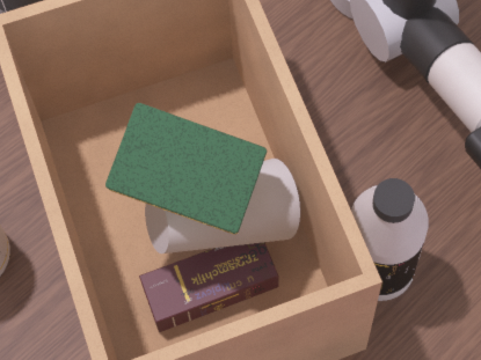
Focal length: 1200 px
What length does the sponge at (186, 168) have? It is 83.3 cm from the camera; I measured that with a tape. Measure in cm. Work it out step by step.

Distance = 83.3 cm (given)
Endpoints: (120, 145), (252, 192)
Size in the image = √((252 − 120)² + (192 − 145)²) = 140 px
Real size = distance × size in the image ÷ focal length = 83.3 × 140 ÷ 1200 = 9.7 cm
